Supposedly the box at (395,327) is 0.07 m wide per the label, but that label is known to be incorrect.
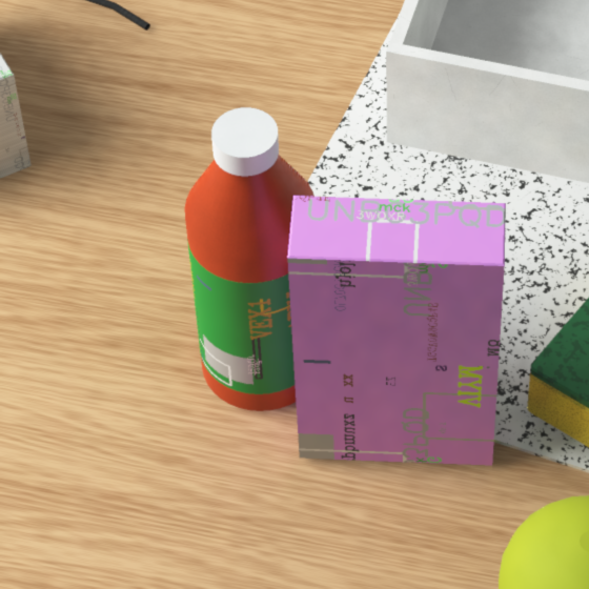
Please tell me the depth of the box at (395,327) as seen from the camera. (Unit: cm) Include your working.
Physical span: about 9.6 cm
Opposite edges: (292, 326), (500, 334)
Apparent span = sqrt((500 - 292)^2 + (334 - 326)^2) = 208 px
Focal length: about 2310 px
Distance = focal length * physical span / apparent span = 2310 * 9.6 / 208 = 106.6 cm
